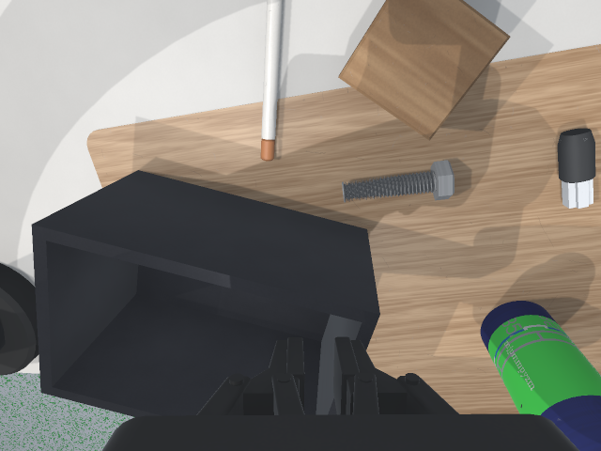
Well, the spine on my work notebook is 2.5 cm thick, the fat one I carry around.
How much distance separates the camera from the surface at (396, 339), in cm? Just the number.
25.7
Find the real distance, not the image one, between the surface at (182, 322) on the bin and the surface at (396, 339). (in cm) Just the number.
14.2
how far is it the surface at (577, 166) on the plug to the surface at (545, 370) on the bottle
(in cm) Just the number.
10.2
